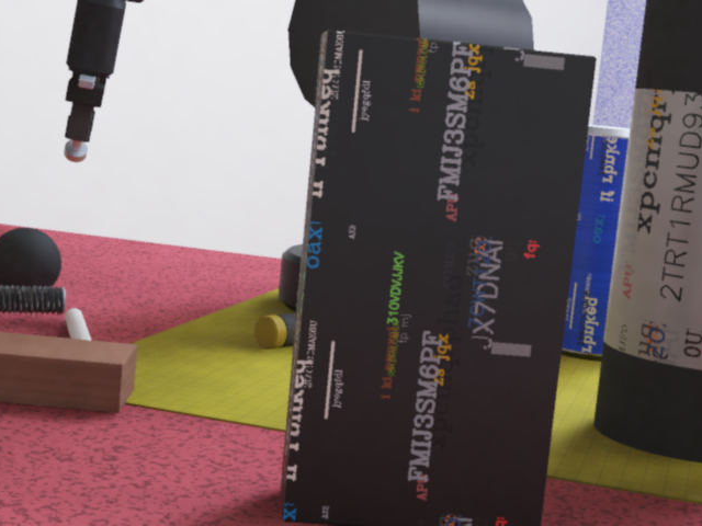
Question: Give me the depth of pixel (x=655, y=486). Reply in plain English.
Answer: The camera is 20.3 inches from pixel (x=655, y=486).

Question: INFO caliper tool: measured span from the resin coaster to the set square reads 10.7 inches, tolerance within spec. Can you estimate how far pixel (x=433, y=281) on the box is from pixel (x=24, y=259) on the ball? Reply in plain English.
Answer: About 15.7 inches, straight-line.

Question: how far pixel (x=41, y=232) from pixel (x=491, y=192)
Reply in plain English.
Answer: roughly 16.6 inches

